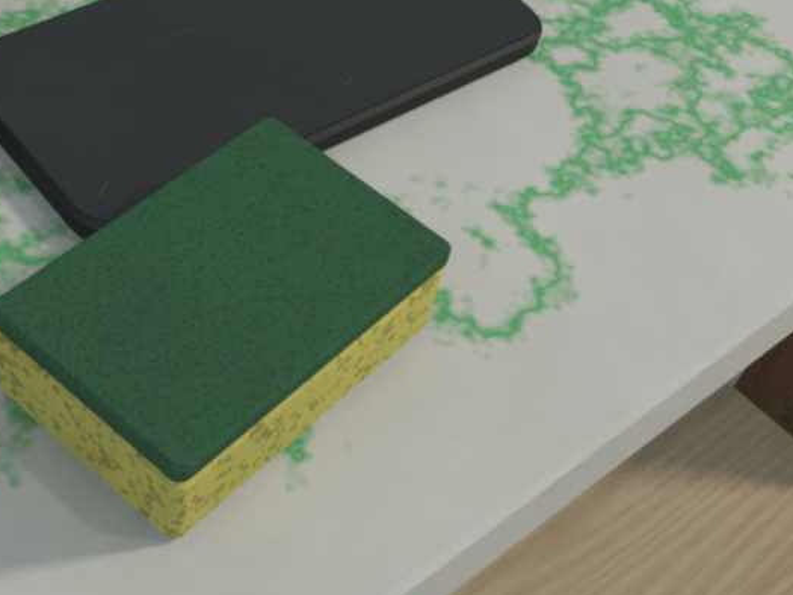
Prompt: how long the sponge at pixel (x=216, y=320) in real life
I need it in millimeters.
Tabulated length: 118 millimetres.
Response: 118 millimetres

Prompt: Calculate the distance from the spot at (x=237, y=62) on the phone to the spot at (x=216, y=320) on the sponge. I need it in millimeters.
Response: approx. 142 millimetres

